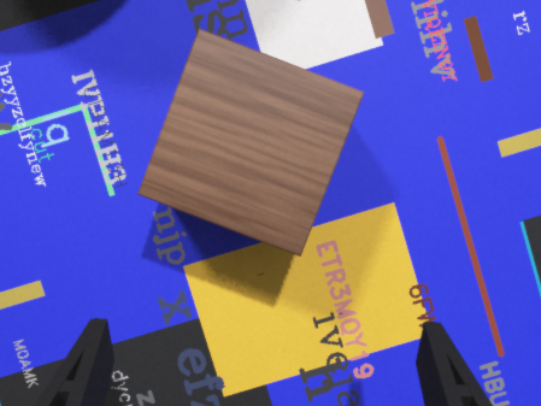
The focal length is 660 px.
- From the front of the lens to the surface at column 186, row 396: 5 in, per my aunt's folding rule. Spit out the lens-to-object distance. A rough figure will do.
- 5 in
